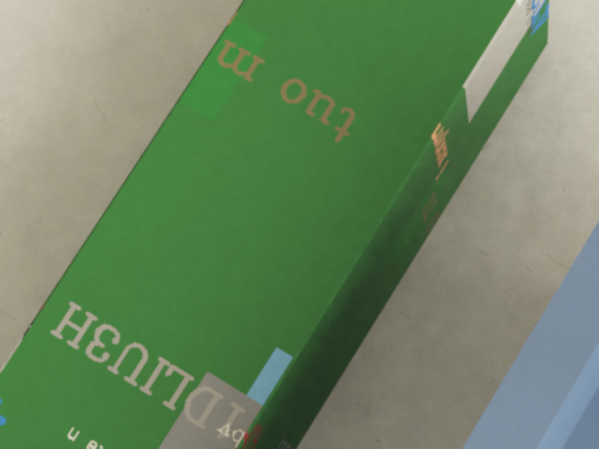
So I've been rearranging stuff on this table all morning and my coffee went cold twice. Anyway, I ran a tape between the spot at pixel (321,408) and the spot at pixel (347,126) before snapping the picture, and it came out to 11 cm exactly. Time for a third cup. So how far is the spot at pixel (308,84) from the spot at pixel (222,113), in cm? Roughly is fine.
Straight line: 3 cm.
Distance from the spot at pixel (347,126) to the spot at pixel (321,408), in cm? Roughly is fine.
It comes to 11 cm.
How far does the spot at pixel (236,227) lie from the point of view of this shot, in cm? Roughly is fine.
48 cm from the camera.
